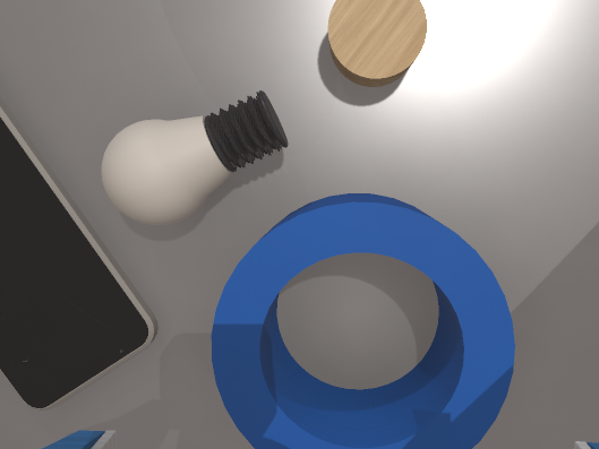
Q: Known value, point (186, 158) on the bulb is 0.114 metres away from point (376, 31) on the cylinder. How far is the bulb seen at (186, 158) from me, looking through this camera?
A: 0.24 metres
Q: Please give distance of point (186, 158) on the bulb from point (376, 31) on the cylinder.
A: 0.114 metres
